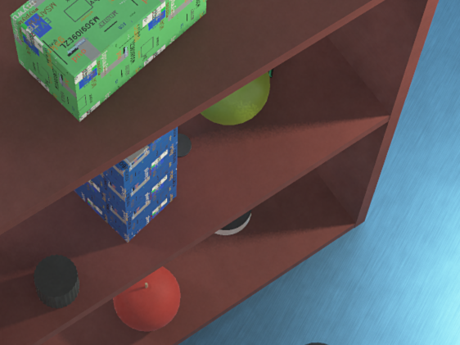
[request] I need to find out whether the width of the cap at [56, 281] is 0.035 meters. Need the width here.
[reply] ~0.037 meters
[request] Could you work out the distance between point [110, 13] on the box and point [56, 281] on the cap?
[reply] ~0.339 meters
